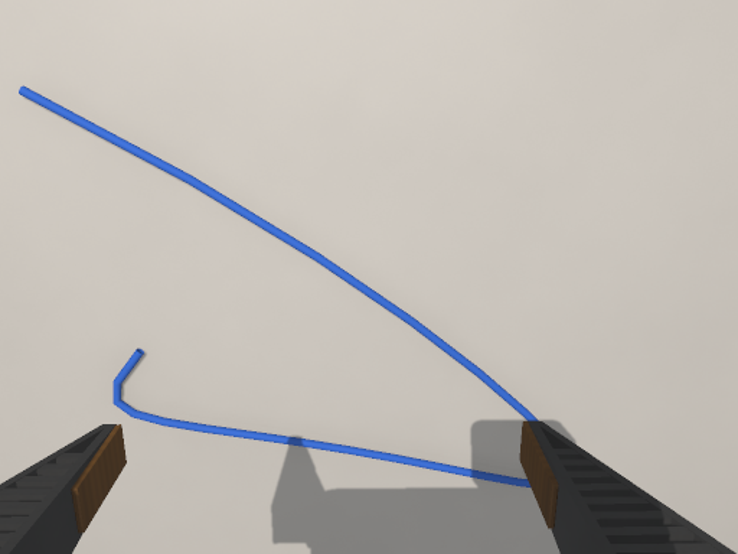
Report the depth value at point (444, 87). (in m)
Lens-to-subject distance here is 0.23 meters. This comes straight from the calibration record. 0.23 meters
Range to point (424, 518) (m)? 0.283 meters
